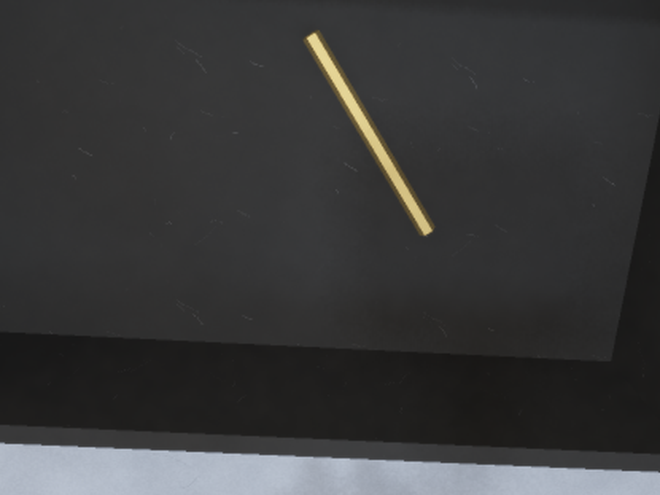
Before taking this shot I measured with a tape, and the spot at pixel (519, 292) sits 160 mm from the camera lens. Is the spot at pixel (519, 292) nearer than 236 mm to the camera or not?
yes

